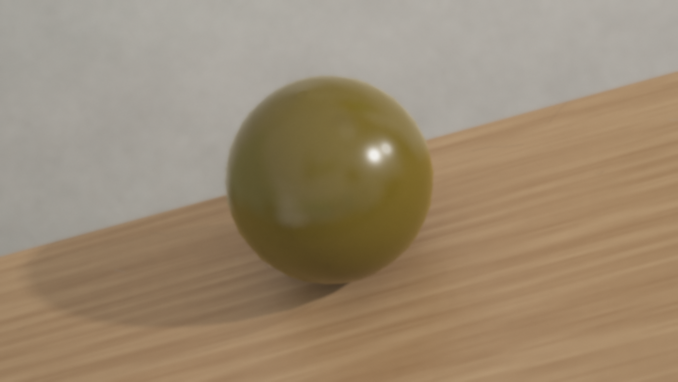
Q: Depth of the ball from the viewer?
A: Roughly 7 in.
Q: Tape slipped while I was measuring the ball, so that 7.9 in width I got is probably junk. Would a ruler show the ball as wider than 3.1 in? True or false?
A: False.
